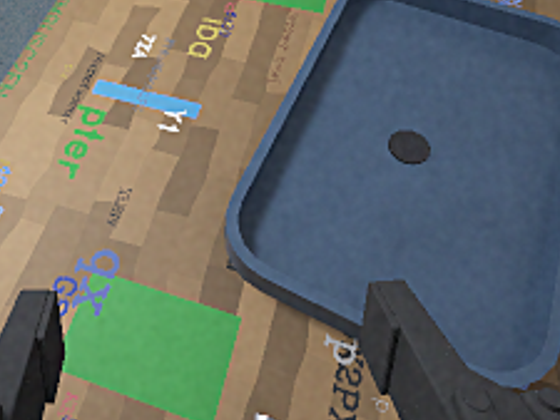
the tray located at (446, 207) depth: 34.9 cm
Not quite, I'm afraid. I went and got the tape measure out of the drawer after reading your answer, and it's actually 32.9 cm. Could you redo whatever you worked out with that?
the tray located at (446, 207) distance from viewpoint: 32.9 cm
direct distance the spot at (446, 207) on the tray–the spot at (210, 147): 13.9 cm
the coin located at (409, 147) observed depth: 34.2 cm
